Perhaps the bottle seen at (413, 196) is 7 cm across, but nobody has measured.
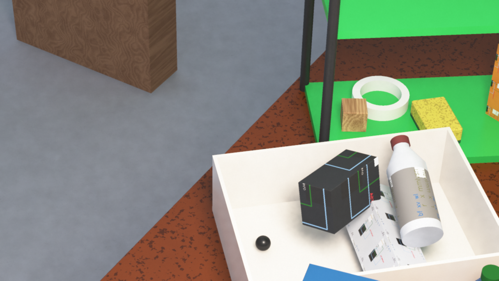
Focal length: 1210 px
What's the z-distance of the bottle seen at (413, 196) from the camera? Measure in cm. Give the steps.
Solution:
Actual size ≈ 6.3 cm
Edges: (391, 195), (431, 186)
Apparent size = √((431 - 391)² + (195 - 186)²) = 41 px
Distance from the camera = focal length × actual size / apparent size = 1210 × 6.3 / 41 = 185.9 cm
